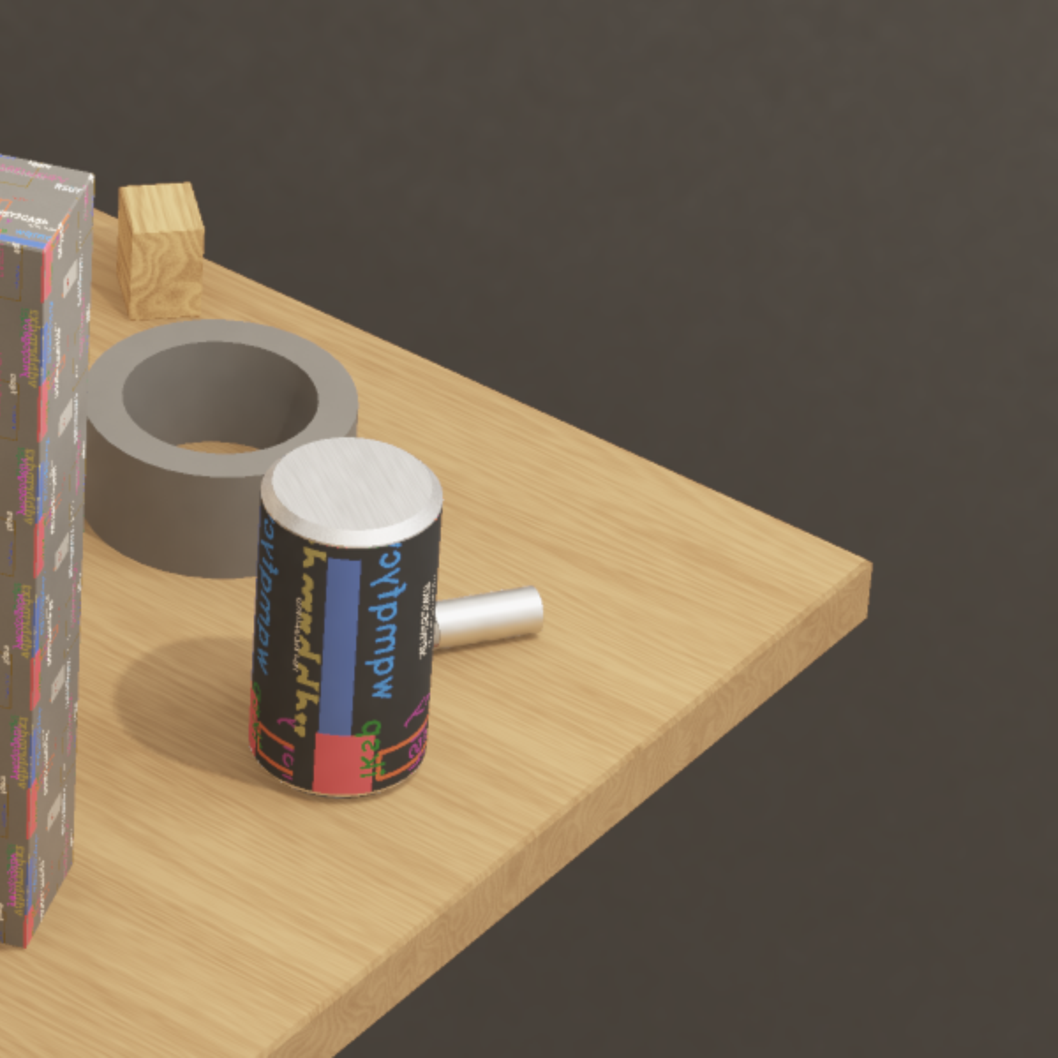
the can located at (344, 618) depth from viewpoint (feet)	8.7
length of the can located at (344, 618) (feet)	0.4
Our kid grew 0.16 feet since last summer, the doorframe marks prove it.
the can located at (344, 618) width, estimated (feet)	0.2
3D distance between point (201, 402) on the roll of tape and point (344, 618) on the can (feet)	0.8
